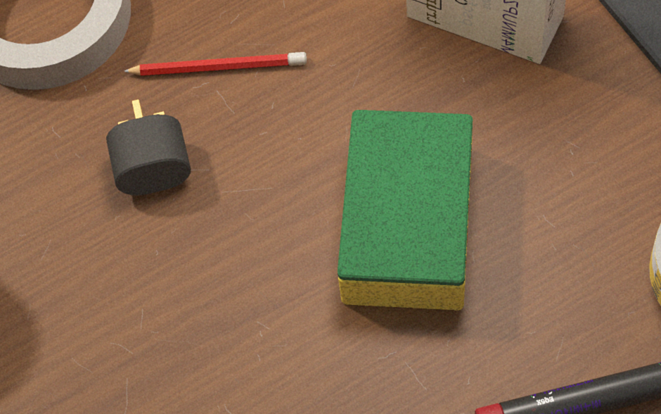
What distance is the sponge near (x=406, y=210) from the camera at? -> About 85.7 cm
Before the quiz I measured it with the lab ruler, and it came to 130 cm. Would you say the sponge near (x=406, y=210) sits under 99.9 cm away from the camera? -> No
